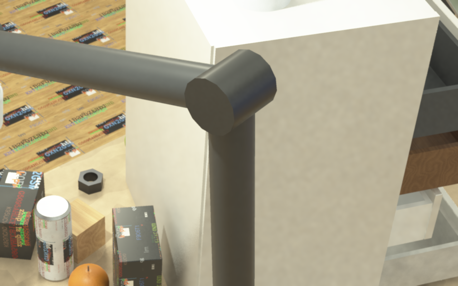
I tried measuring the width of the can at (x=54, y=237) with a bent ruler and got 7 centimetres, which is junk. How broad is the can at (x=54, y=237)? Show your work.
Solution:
Depth ≈ 152.2 cm
Opposite edges: (36, 239), (72, 236)
Apparent size = √((72 - 36)² + (239 - 236)²) = 36 px
Focal length ≈ 1030 px
Real size = depth · apparent size / focal length = 152.2 · 36 / 1030 = 5.3 cm
